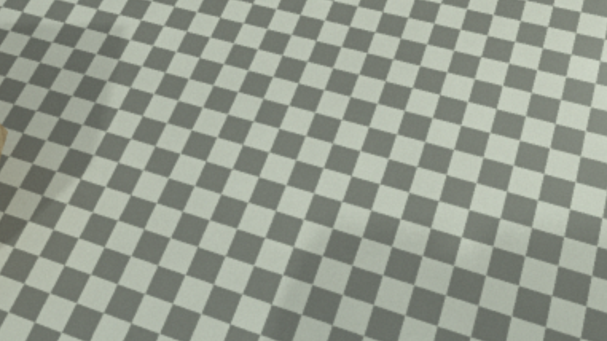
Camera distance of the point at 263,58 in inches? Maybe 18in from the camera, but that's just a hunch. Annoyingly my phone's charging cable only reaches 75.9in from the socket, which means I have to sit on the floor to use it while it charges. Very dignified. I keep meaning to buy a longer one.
The scene depth at the point at 263,58 is 8.7in.
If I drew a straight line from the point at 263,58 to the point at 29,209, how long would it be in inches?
The direct distance between the point at 263,58 and the point at 29,209 works out to 3.7in.
